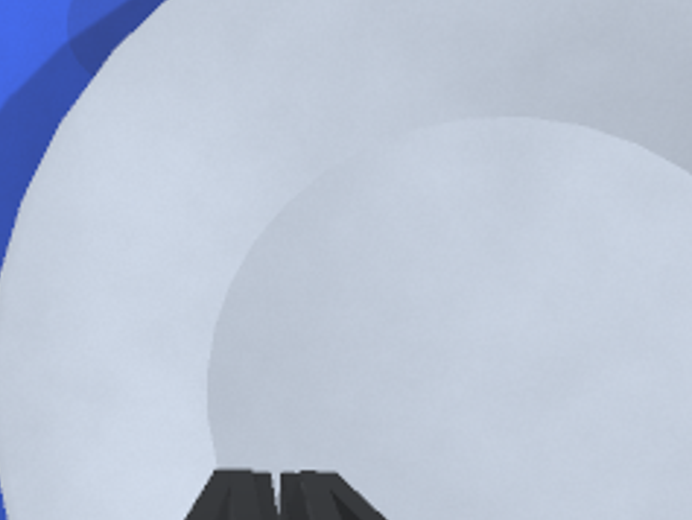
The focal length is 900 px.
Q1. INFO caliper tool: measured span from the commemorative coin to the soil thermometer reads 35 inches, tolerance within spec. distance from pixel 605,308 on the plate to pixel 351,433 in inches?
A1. Around 2.5 inches, point to point.

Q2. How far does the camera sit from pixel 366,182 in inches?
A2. About 8.1 inches from the camera.

